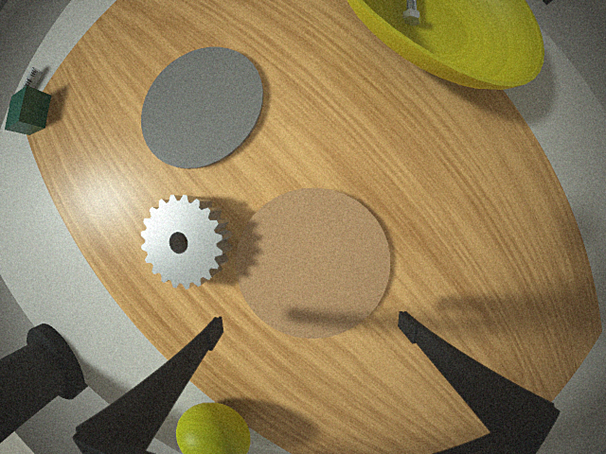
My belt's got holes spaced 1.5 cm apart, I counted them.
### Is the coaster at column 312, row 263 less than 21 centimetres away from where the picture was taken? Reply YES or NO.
YES

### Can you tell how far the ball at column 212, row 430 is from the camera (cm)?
around 12.8 centimetres

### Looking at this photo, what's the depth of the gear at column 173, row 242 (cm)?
around 14.7 centimetres

